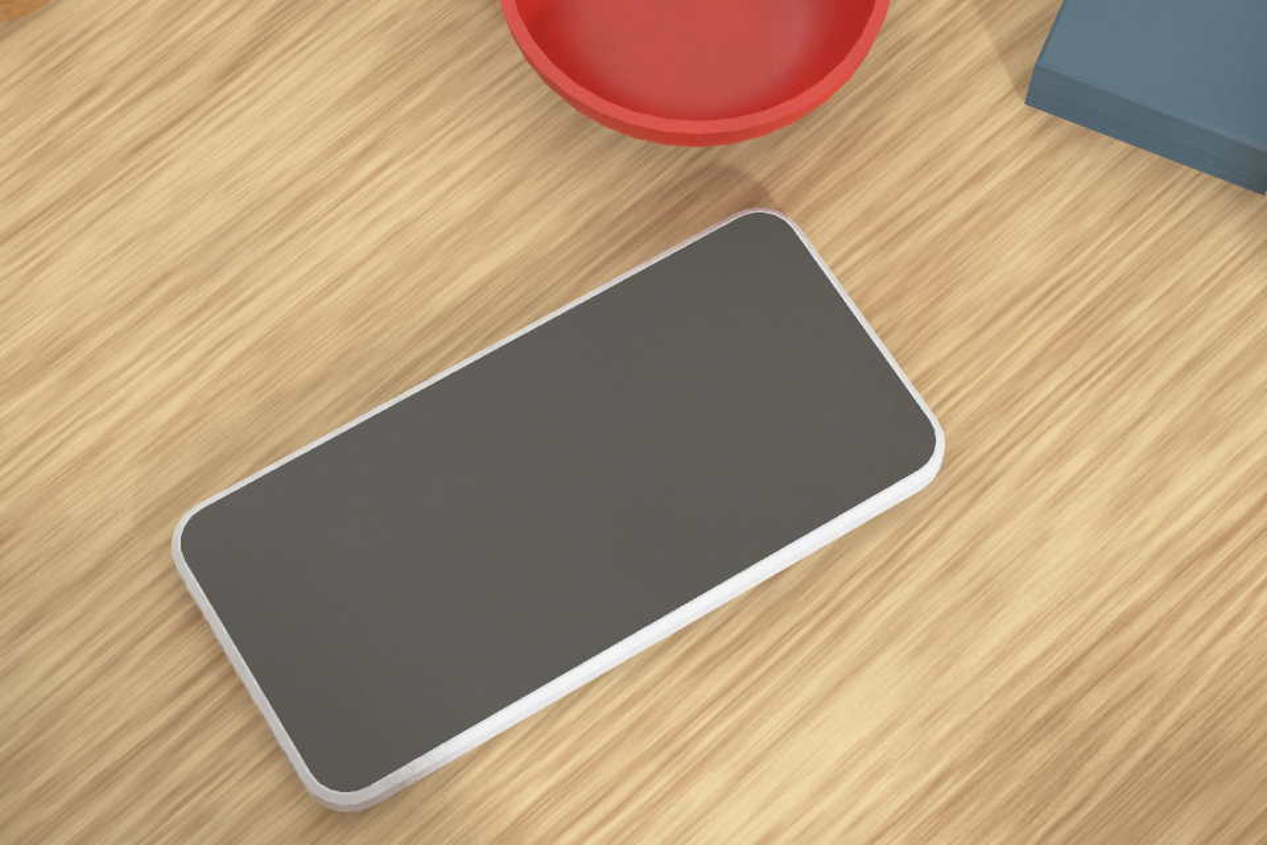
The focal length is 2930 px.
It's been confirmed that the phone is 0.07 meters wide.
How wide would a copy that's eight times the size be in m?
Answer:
It works out to 0.56 meters.
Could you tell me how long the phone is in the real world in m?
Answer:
It's 0.14 meters long.
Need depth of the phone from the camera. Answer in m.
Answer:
Depth: 0.58 meters.
